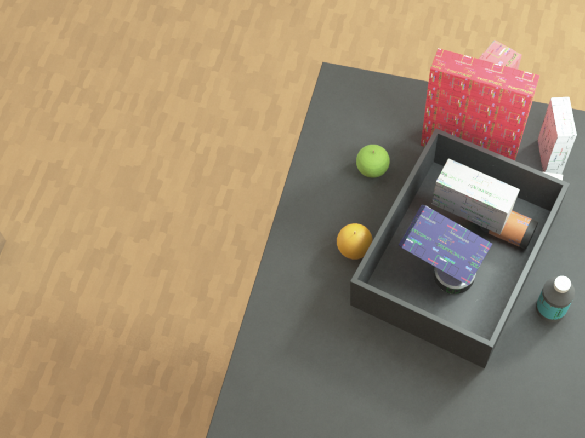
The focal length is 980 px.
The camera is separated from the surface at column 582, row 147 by 2.18 m.
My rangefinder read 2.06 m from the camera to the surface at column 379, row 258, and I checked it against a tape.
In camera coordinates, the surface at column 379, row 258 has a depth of 2.06 m.
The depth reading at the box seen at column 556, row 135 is 2.02 m.
